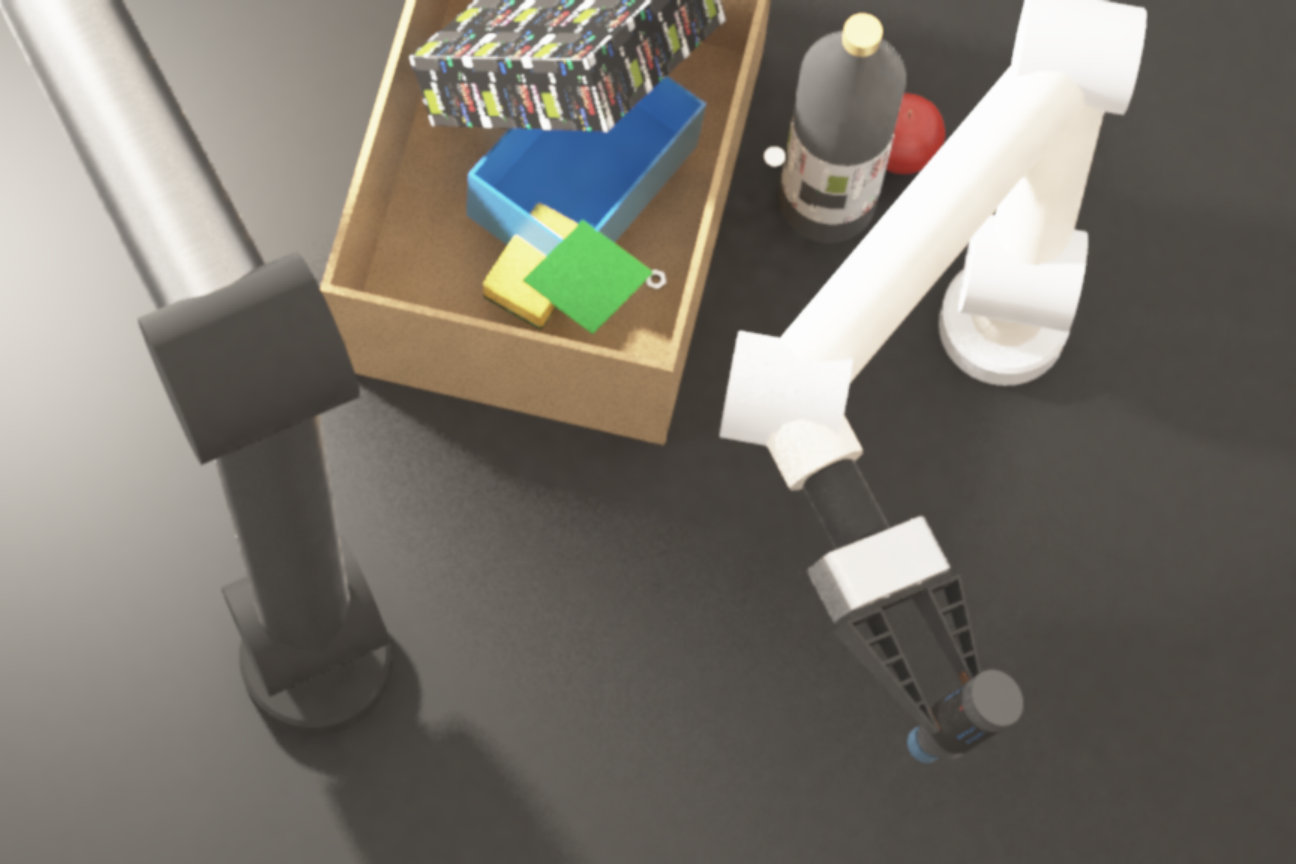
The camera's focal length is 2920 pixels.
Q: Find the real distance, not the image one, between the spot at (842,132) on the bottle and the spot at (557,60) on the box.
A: Roughly 0.25 m
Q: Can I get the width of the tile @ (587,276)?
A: Roughly 0.08 m
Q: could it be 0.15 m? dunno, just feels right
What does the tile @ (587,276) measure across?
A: Roughly 0.08 m
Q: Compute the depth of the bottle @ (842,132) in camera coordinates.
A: Roughly 2.43 m
